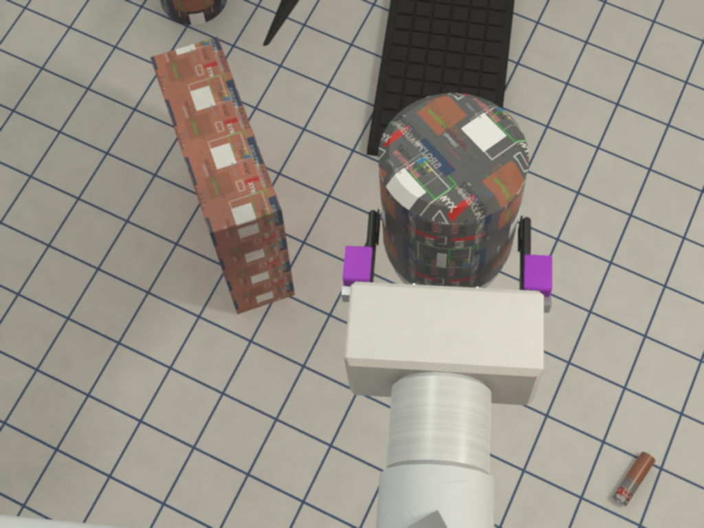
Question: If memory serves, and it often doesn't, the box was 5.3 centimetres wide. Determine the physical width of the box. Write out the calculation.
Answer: Depth: about 78.0 cm
Edge pixels: (193, 186), (263, 162)
Apparent size = sqrt((263 - 193)^2 + (186 - 162)^2) = 74 px
Focal length: about 1010 px
True size = depth * apparent size / focal length = 78.0 * 74 / 1010 = 5.7 cm
